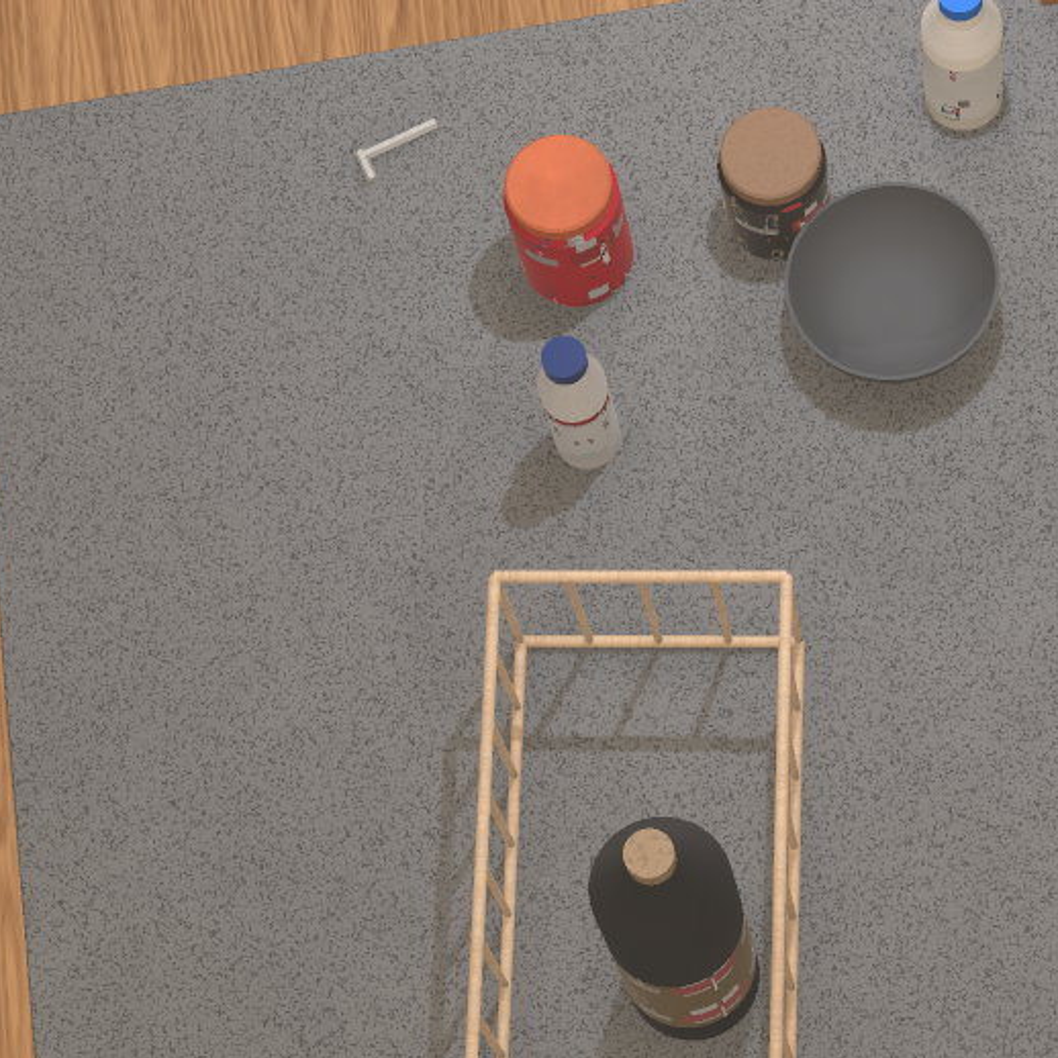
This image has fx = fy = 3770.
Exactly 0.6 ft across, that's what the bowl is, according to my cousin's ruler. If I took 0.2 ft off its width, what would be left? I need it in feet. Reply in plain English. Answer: That comes to 0.4 ft.
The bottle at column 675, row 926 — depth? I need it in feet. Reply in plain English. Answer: Depth: 9.4 ft.
